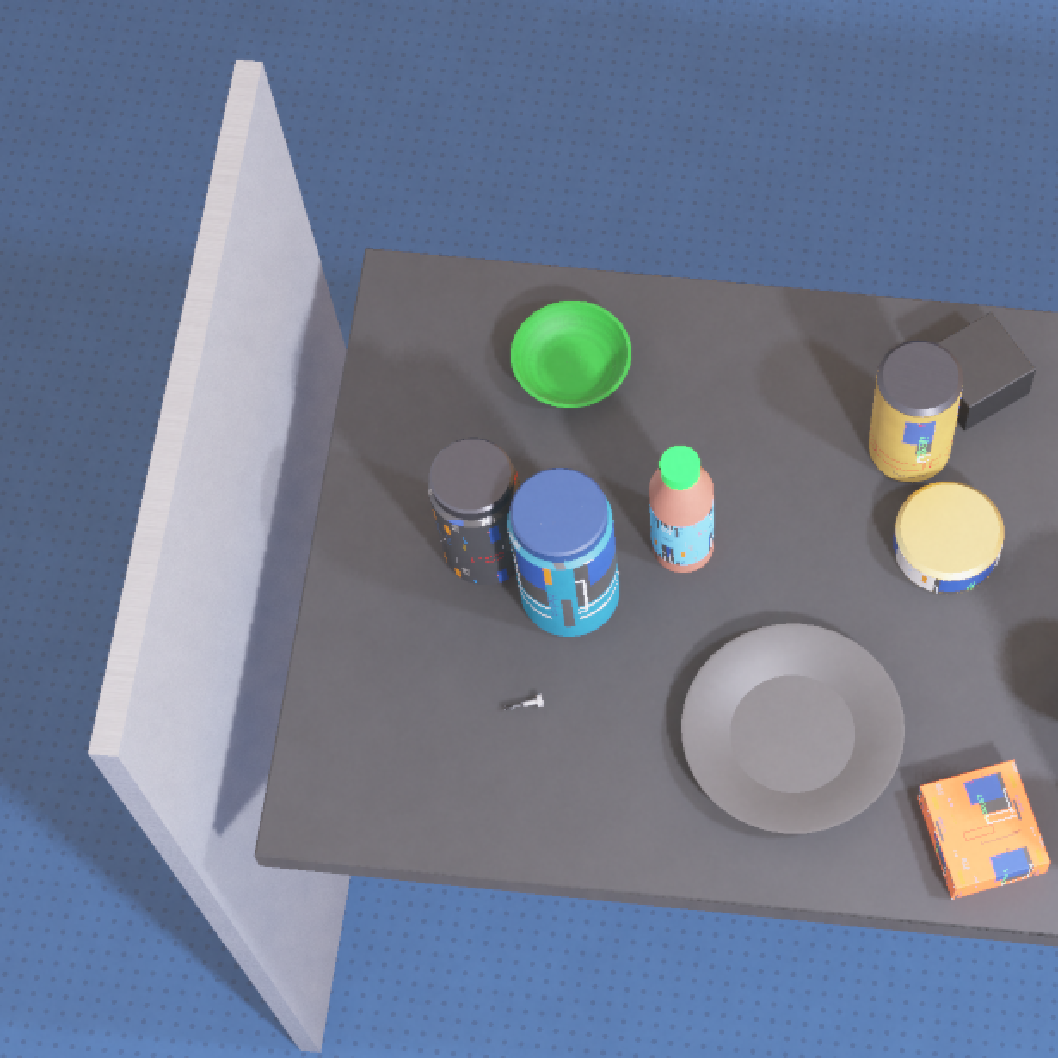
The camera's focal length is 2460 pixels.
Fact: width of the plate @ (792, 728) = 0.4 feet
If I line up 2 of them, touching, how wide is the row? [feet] 0.8 feet.
